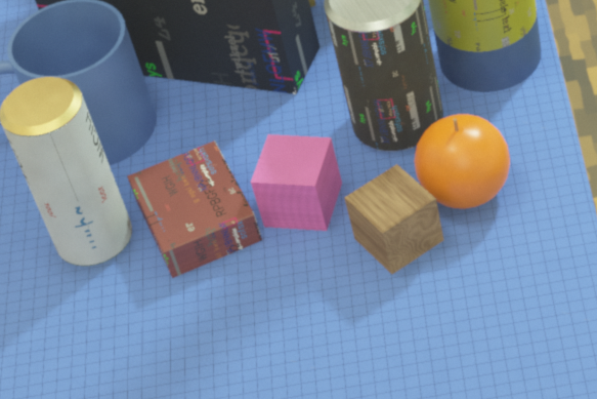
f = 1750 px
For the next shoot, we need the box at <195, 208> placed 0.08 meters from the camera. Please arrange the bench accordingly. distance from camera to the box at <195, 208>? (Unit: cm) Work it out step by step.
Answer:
Actual size ≈ 6.6 cm
Endpoints: (148, 227), (240, 189)
Apparent size = sqrt((240 - 148)^2 + (227 - 189)^2) = 100 px
Distance = focal length * actual size / apparent size = 1750 * 6.6 / 100 = 115.5 cm
